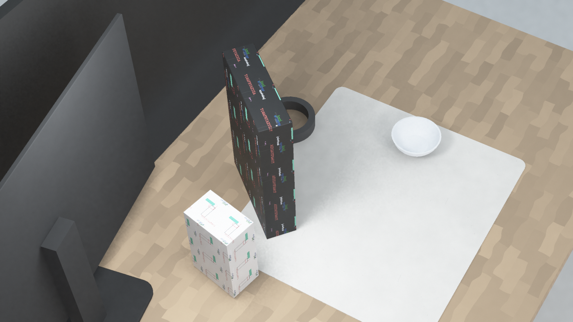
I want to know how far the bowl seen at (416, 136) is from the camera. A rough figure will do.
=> 1.8 m.
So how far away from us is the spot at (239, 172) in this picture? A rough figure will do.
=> 1.8 m.
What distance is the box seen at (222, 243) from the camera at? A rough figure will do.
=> 1.5 m.
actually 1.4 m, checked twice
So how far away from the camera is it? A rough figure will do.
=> 1.4 m.
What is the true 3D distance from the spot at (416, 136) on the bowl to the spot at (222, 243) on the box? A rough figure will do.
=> 0.5 m.
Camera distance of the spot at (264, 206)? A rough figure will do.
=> 1.5 m.
